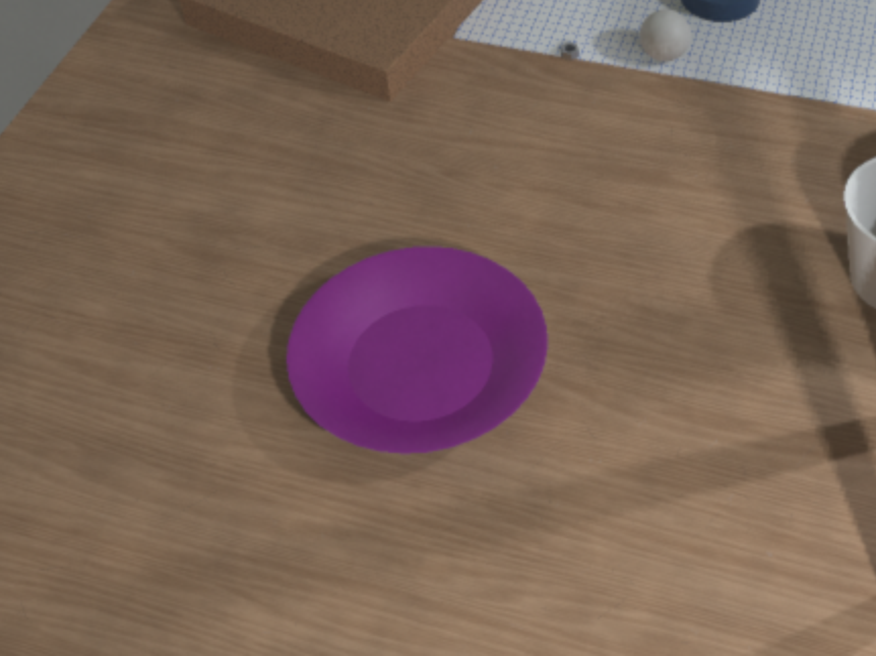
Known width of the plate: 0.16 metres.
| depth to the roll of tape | 1.165 metres |
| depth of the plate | 0.938 metres |
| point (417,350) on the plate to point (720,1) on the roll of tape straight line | 0.397 metres |
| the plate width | 0.16 metres |
